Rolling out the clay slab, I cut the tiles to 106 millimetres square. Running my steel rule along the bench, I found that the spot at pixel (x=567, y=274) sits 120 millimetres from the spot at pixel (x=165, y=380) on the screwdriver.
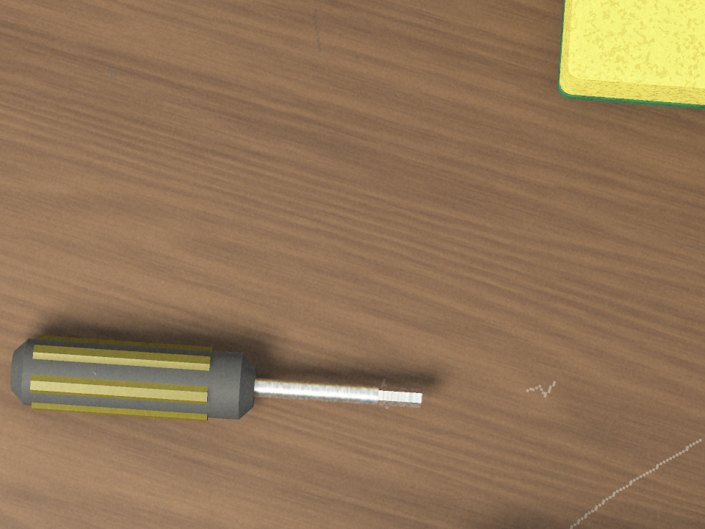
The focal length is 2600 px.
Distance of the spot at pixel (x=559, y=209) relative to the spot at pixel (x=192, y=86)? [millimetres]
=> Approximately 112 millimetres
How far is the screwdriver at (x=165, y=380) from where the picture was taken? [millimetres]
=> Approximately 727 millimetres
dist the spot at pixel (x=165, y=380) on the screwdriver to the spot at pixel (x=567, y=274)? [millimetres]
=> 120 millimetres
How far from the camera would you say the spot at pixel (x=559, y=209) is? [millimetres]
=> Approximately 750 millimetres
